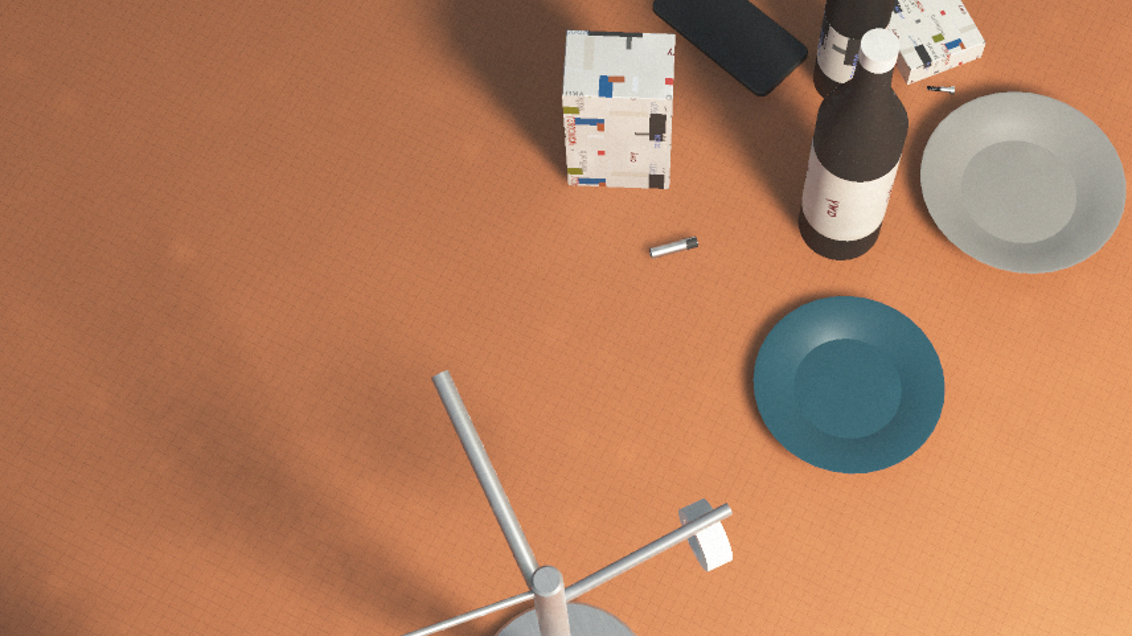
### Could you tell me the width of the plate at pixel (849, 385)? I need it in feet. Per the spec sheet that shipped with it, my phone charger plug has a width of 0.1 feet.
0.5

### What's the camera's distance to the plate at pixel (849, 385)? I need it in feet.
5.2

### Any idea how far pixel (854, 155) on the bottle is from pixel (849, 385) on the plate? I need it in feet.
0.7

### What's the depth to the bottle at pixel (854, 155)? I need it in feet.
4.8

